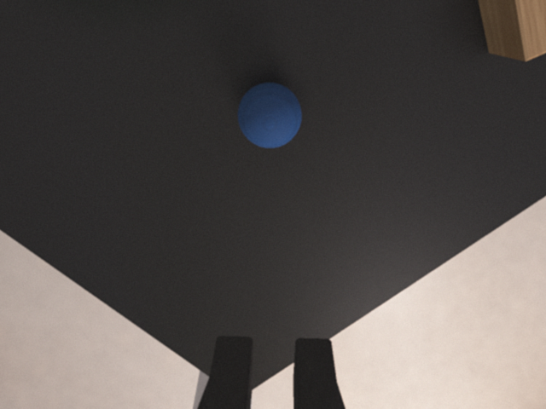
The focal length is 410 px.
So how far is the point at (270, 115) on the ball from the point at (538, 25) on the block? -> 16 cm
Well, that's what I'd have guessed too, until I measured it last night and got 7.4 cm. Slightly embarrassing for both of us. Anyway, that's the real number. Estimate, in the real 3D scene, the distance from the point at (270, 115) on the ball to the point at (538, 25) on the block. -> 7.4 cm
